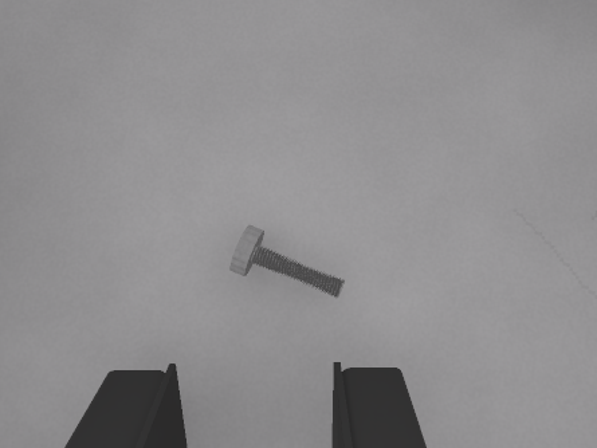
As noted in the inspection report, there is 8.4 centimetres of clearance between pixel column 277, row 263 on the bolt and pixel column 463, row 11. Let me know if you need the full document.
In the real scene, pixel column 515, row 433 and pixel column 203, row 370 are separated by 7.3 centimetres, point to point.
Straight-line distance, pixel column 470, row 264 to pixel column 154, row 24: 10.2 centimetres.
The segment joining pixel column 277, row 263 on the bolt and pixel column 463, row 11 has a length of 8.4 centimetres.
